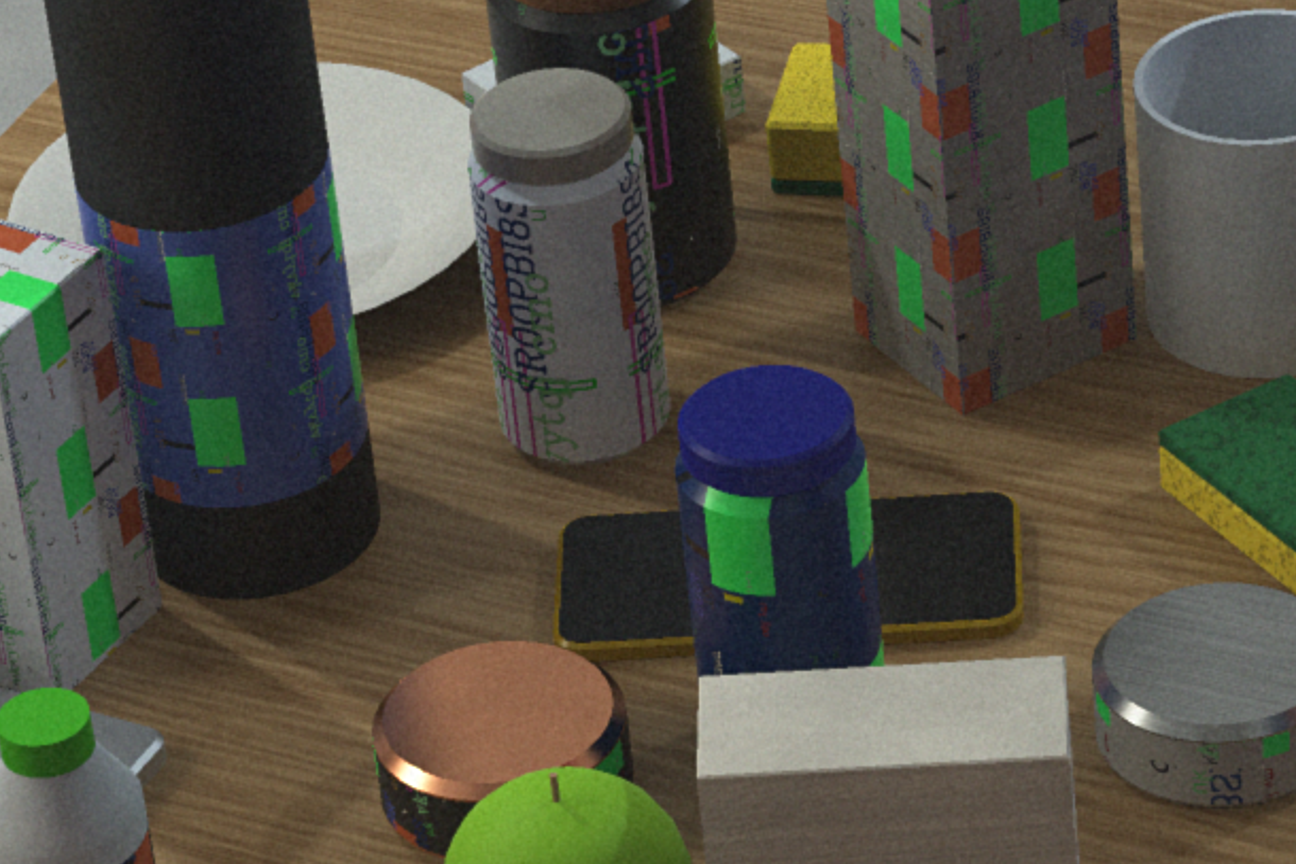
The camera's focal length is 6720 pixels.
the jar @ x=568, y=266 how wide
My estimate is 0.06 m.

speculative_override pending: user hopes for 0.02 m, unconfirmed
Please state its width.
Around 0.06 m, I'd say.

